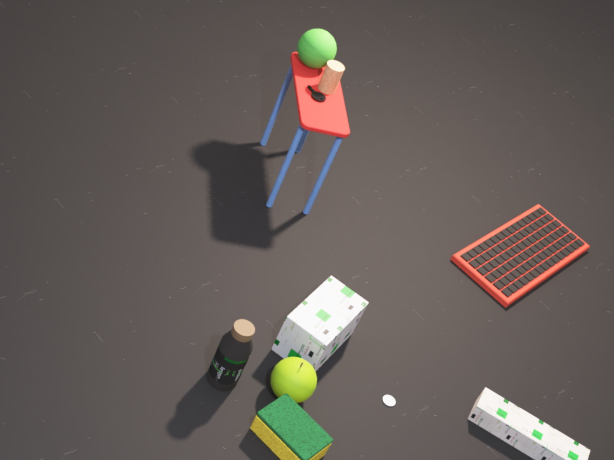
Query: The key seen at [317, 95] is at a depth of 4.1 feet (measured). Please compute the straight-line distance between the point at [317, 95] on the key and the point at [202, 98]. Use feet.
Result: ~0.7 feet
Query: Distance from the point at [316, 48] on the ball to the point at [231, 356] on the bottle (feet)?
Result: ~1.4 feet
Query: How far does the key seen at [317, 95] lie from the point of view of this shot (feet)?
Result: 4.1 feet
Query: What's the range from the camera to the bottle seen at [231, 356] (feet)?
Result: ~3.4 feet
